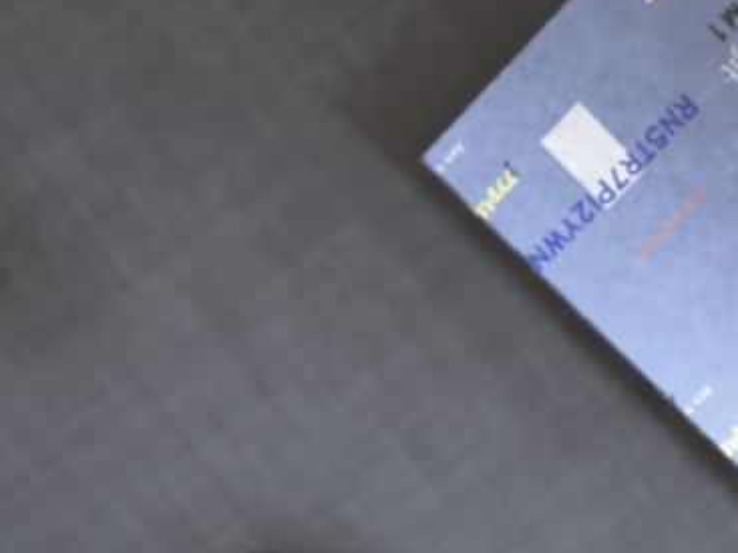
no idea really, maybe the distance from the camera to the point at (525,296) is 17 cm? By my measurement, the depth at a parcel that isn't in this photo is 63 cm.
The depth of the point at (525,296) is 19 cm.
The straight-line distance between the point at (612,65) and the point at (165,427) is 11 cm.
